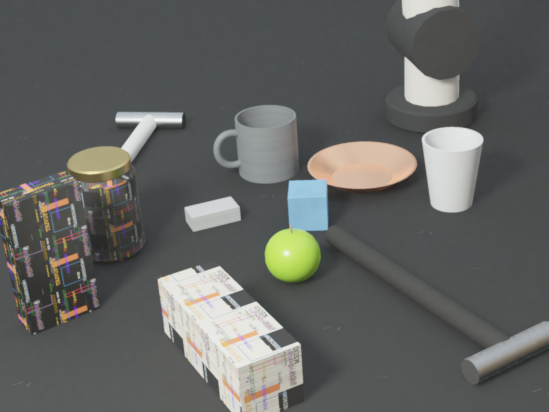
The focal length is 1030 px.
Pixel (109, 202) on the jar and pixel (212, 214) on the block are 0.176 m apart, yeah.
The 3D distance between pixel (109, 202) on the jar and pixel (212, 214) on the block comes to 0.176 m.
